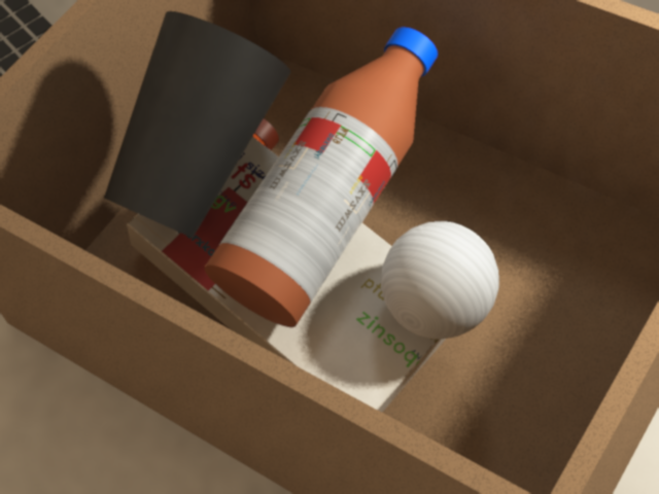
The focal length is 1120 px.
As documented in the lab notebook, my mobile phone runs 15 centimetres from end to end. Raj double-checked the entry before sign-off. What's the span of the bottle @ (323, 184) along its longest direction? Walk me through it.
Distance from the camera ≈ 65.6 cm
Edges: (244, 305), (423, 36)
Span in the image = √((423 - 244)² + (305 - 36)²) = 323 px
True span = distance from the camera × span in the image / focal length = 65.6 × 323 / 1120 = 18.9 cm
